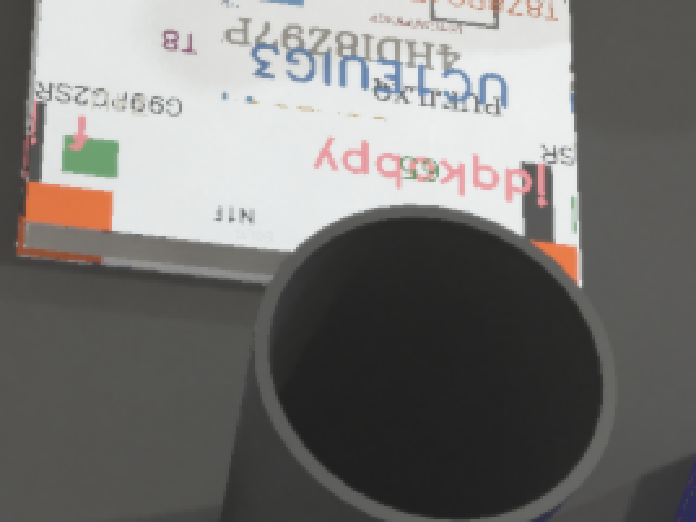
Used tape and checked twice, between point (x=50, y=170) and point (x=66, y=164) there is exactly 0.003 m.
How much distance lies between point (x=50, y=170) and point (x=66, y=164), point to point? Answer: The stated value is 0.003 m.
